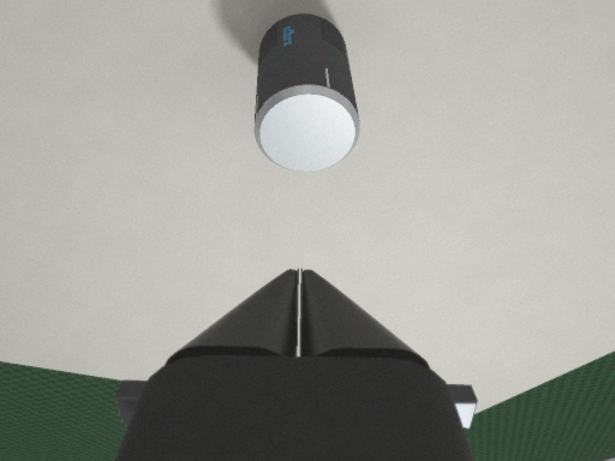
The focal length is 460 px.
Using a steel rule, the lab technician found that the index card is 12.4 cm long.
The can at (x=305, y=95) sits 29.5 cm from the camera.
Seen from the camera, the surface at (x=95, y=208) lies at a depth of 52.3 cm.
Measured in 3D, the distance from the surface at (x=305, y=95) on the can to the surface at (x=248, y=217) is 26.8 cm.
